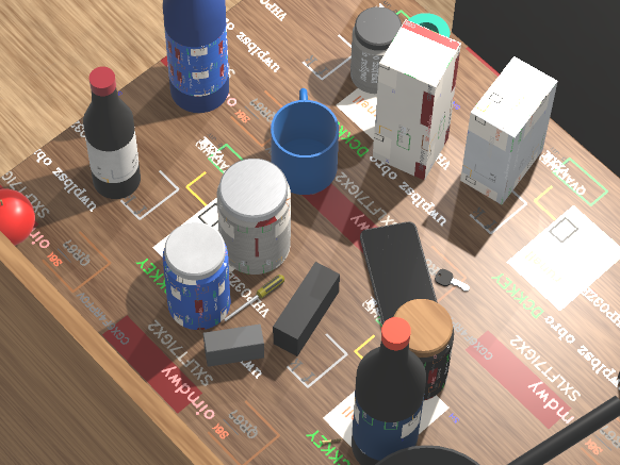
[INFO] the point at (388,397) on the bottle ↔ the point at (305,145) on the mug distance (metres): 0.48
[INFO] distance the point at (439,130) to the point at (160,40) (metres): 1.09
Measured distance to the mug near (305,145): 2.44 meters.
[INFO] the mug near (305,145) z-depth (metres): 2.44
